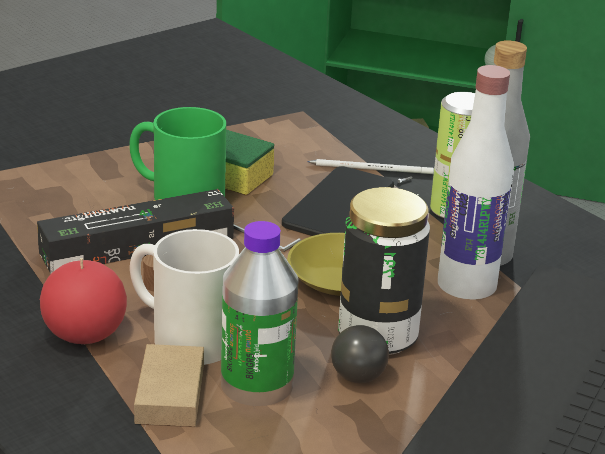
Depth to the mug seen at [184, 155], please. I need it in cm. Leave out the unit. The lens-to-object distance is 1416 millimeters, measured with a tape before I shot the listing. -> 141.6
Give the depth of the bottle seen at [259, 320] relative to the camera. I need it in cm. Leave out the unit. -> 114
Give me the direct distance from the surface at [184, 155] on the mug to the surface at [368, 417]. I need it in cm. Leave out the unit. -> 38.6
